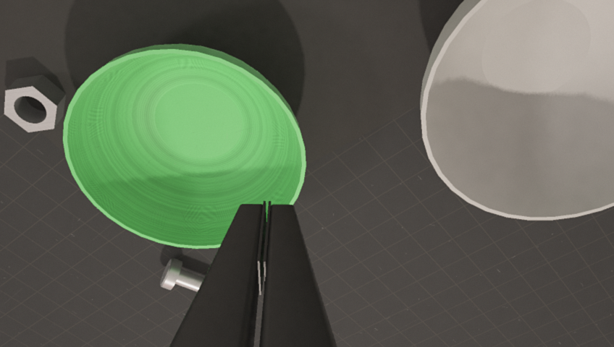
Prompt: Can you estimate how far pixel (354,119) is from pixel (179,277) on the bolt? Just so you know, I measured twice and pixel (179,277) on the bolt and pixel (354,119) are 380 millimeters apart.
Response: 380 millimeters

